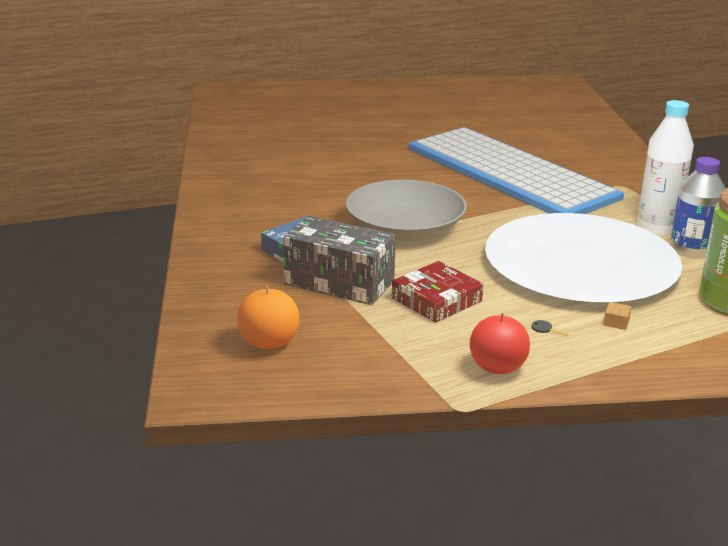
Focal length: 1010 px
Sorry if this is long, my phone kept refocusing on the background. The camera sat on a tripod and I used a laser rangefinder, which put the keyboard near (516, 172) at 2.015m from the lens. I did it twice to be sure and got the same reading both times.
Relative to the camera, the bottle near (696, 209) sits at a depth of 1.7m.
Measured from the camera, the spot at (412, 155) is 2.146m away.
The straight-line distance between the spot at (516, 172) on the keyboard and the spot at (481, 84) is 0.629m.
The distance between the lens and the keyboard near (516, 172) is 2.015m.
